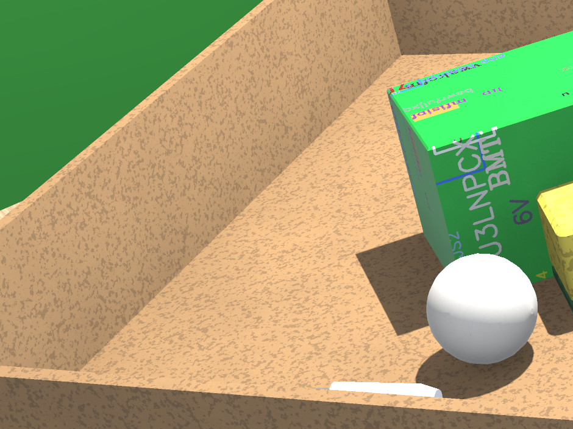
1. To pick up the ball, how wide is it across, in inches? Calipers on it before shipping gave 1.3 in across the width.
1.3 in
